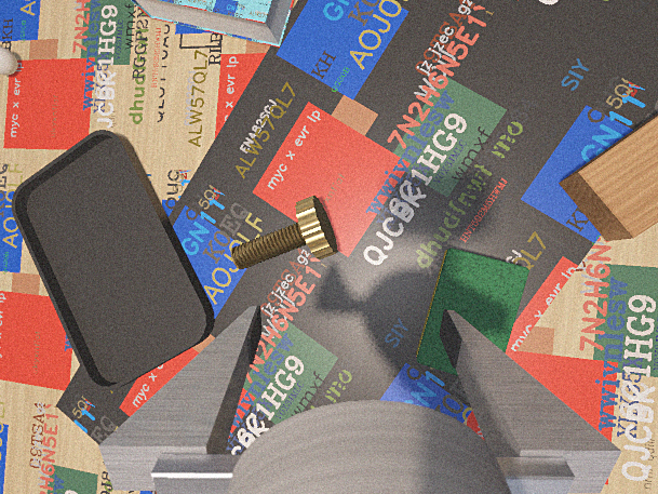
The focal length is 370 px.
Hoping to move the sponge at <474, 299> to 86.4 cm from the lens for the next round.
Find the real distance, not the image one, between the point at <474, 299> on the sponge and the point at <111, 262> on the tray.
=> 32 cm
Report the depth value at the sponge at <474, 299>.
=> 26 cm
